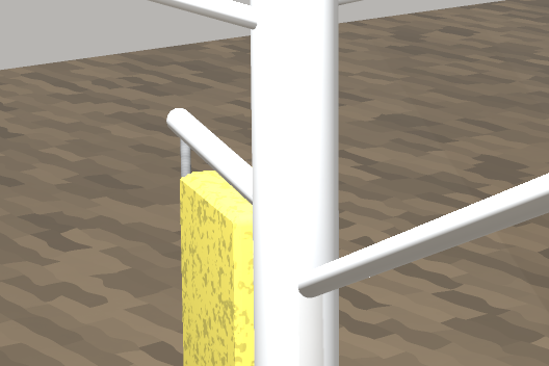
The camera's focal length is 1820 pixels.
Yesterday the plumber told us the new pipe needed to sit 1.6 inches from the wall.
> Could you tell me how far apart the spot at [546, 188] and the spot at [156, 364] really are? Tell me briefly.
Looks like 93.4 inches.
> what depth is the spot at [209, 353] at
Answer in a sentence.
It's about 24.1 inches away.
